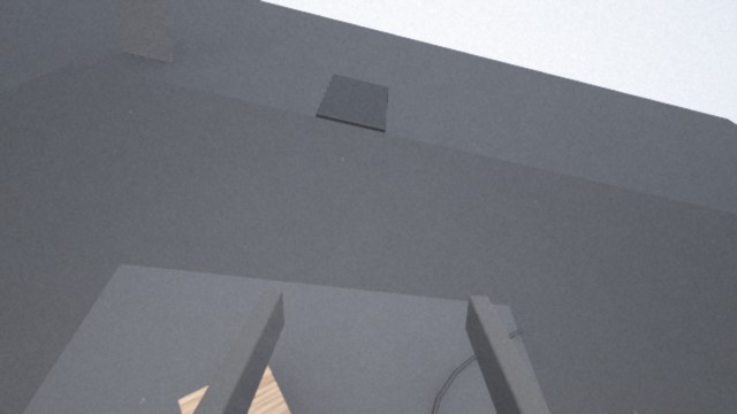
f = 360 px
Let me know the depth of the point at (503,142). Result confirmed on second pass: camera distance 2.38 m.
2.38 m from the camera.

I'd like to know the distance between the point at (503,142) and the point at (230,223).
I get 2.348 m.

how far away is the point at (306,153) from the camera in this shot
It's 0.425 m away.

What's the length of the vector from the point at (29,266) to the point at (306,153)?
0.262 m

